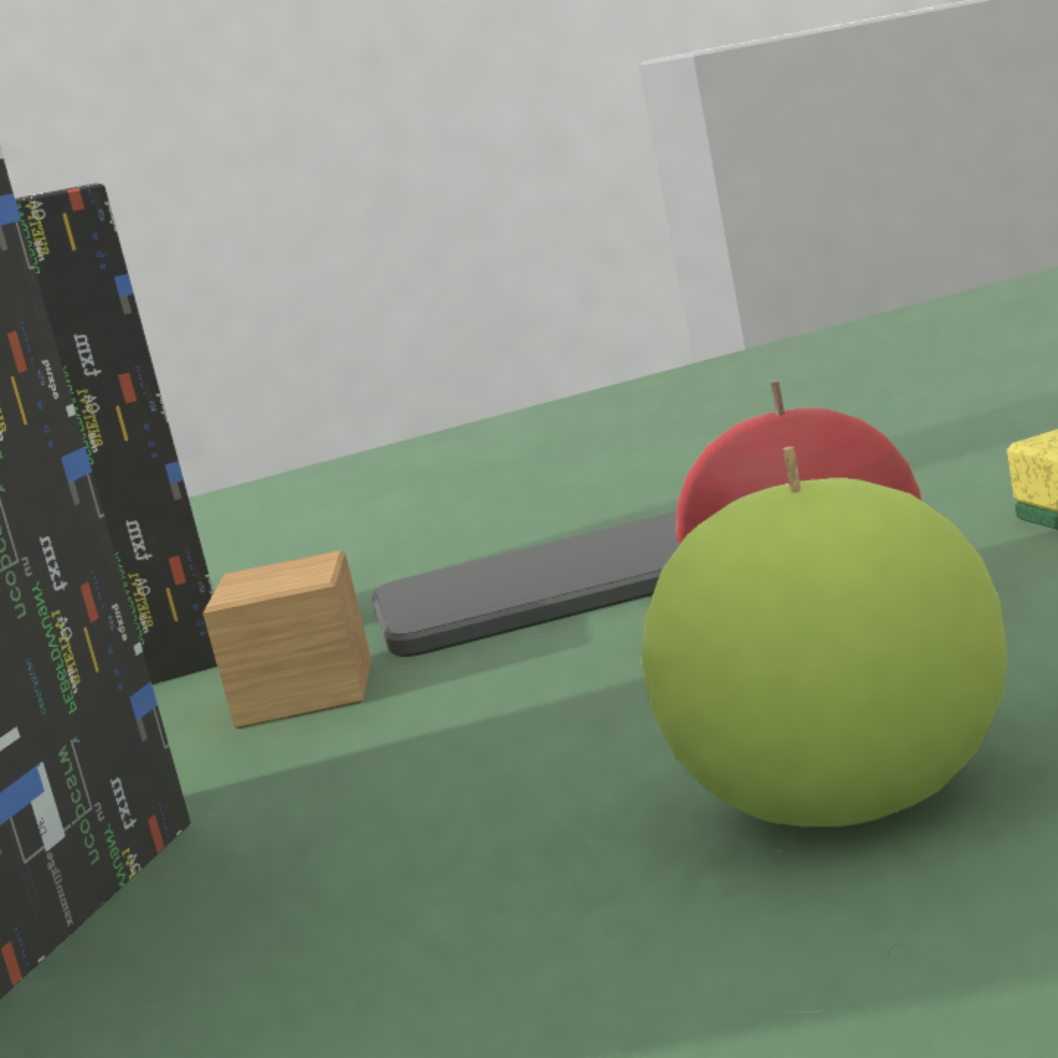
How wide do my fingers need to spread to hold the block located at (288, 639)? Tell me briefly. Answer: About 4.5 centimeters across.
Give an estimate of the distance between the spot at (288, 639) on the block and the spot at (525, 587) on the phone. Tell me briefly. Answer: ~9.8 centimeters
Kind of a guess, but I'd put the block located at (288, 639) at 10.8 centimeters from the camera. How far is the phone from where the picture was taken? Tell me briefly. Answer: Roughly 62.2 centimeters from the viewpoint.
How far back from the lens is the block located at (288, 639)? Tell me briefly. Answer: About 55 centimeters.
